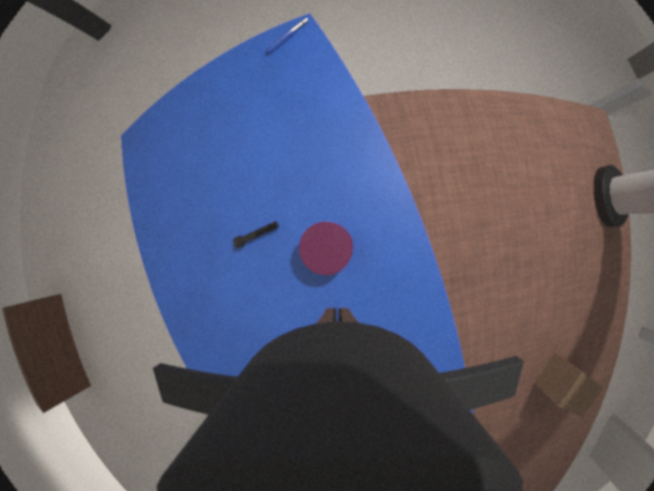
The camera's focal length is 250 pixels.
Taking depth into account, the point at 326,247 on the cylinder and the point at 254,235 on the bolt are 7.9 centimeters apart.
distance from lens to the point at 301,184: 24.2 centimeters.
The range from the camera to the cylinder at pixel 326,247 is 21.5 centimeters.
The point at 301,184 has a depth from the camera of 24.2 centimeters.
